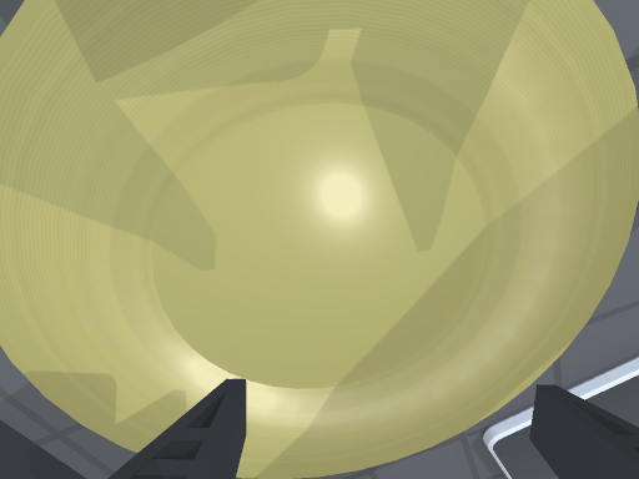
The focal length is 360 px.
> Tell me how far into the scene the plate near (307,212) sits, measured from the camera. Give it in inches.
about 4.8 inches
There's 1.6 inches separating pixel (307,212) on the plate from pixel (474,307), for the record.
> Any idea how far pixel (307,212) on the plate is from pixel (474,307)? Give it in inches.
1.6 inches
